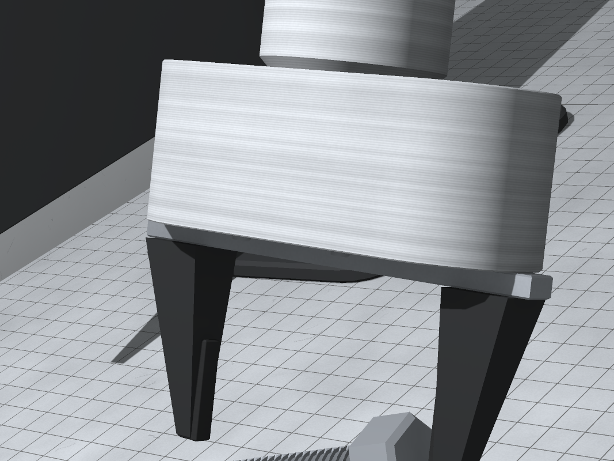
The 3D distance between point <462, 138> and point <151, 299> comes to 51 cm.
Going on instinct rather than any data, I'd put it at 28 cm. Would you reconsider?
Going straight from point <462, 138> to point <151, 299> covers 51 cm.
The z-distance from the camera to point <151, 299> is 91 cm.
